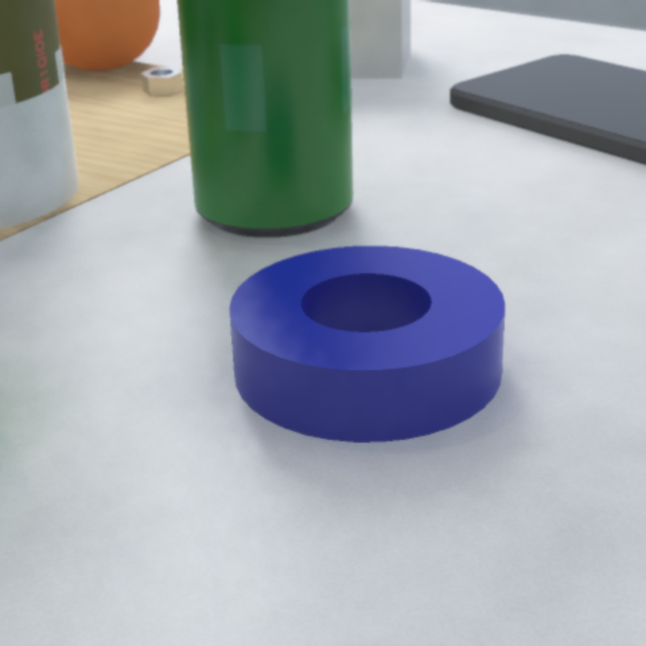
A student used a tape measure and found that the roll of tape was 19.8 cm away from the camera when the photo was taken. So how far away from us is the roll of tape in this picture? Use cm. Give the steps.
Depth = 19.8 cm (as stated)
No estimate is needed, so the answer is 19.8 cm.
